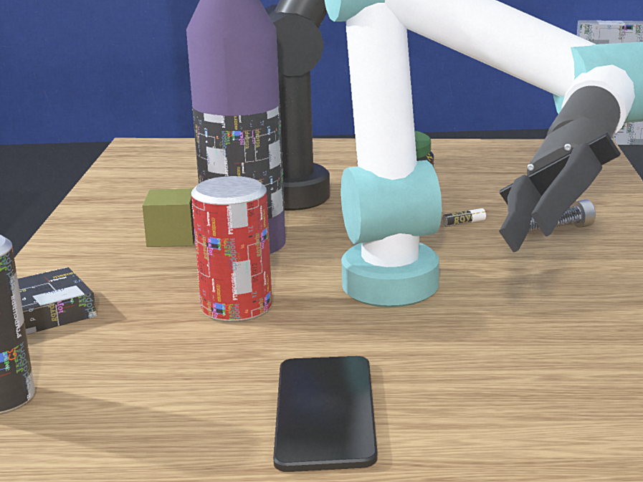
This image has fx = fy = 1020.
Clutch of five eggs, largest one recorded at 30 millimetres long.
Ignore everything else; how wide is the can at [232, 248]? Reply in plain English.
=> The physical width of the can at [232, 248] comes out to 64 millimetres.
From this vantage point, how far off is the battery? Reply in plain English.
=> The camera is separated from the battery by 1167 millimetres.
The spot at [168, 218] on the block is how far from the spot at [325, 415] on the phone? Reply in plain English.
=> The Euclidean distance from the spot at [325, 415] on the phone to the spot at [168, 218] on the block measures 397 millimetres.
